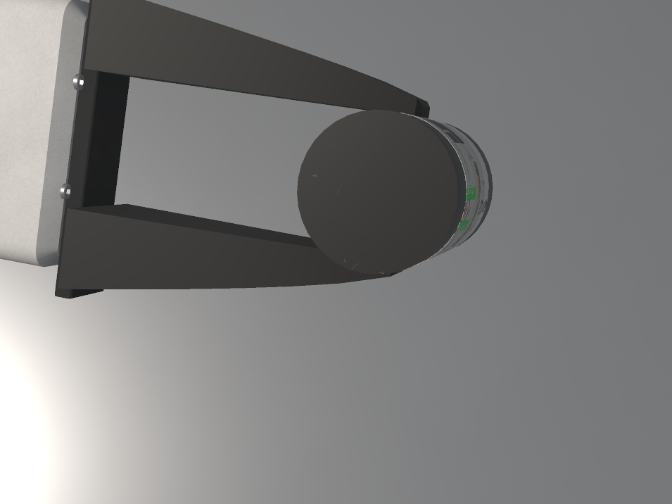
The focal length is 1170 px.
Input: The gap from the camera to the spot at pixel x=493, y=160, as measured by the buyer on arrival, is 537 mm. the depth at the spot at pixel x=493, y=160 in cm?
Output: 53.7 cm
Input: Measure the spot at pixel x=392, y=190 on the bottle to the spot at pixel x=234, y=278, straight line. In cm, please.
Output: 7.2 cm
